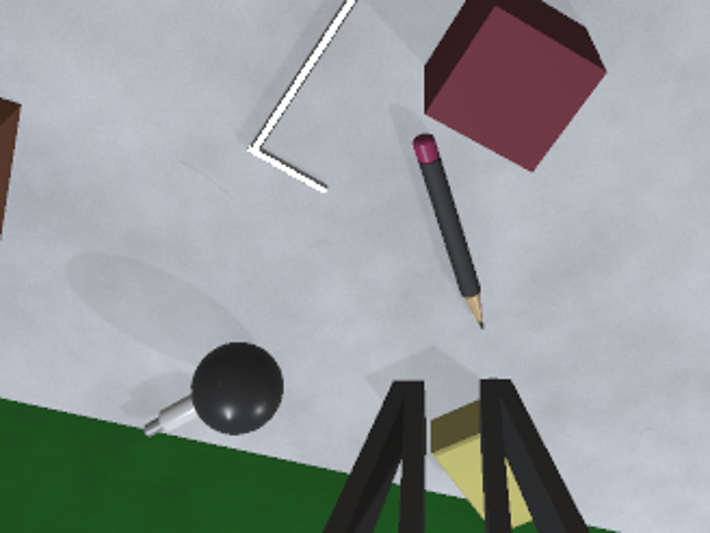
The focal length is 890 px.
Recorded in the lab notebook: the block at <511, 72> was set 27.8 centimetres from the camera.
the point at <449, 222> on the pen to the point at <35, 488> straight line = 61 centimetres
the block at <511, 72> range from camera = 27.8 centimetres
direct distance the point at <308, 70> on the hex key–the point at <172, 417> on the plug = 18 centimetres
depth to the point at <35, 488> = 82.9 centimetres
